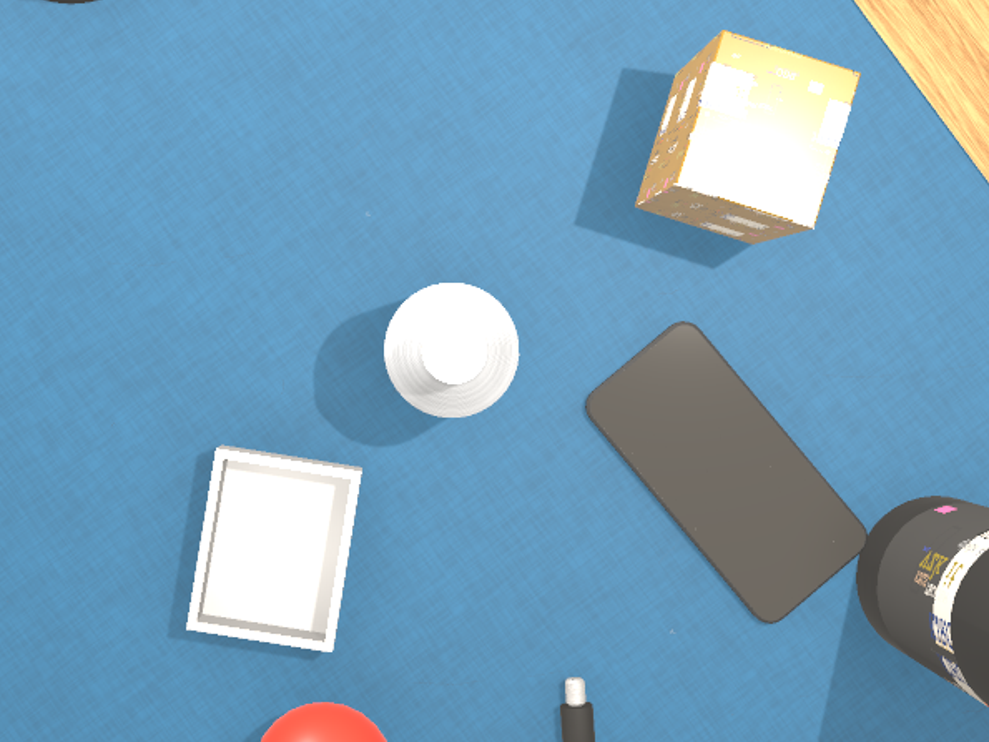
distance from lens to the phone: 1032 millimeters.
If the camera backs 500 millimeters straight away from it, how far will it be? 1532 millimeters
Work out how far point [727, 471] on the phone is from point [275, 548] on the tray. About 281 millimeters
